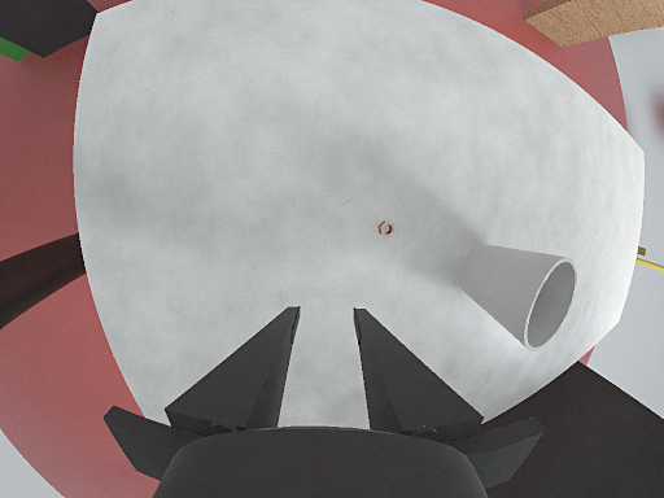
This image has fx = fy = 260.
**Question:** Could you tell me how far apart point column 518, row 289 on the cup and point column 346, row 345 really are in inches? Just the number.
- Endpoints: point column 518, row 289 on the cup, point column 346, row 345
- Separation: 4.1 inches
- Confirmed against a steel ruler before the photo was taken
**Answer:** 4.1

